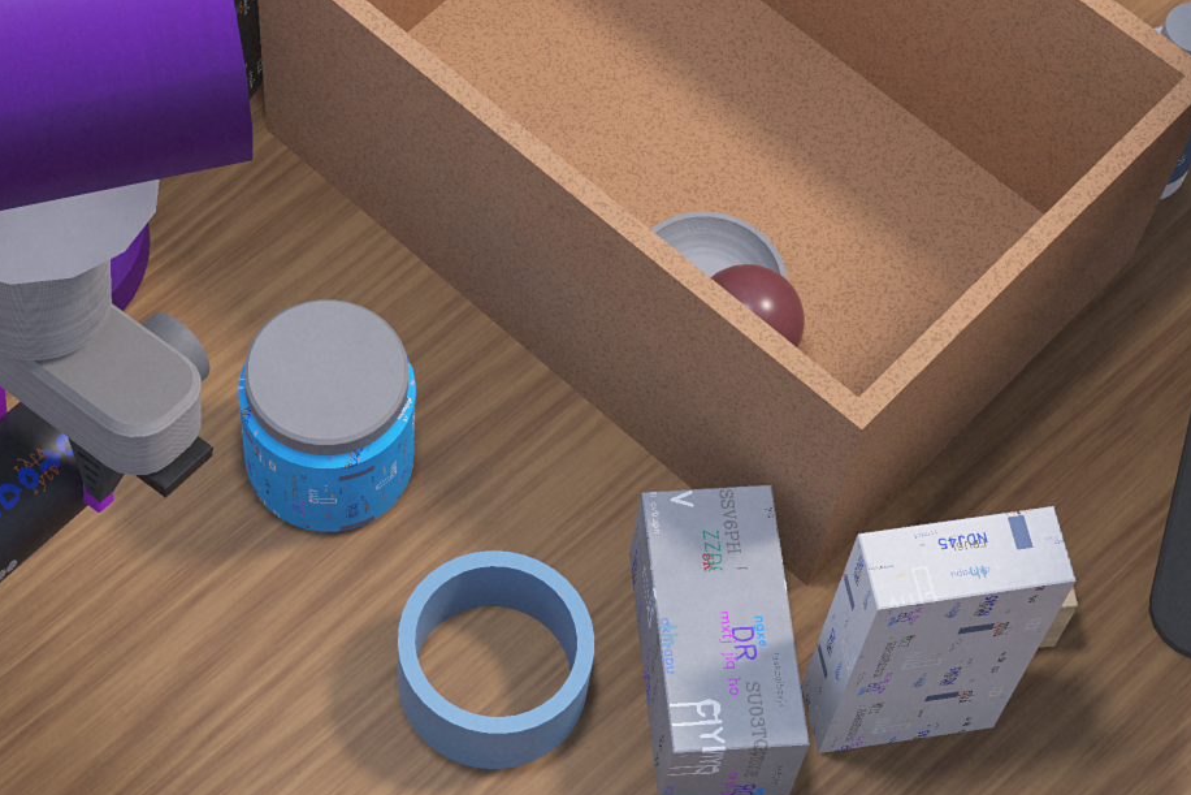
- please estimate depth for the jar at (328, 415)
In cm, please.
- About 126.5 cm
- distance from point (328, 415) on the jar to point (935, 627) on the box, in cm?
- About 29.6 cm
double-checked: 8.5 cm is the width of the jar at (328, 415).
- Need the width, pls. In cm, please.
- 8.5 cm
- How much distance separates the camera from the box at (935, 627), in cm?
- About 120.5 cm
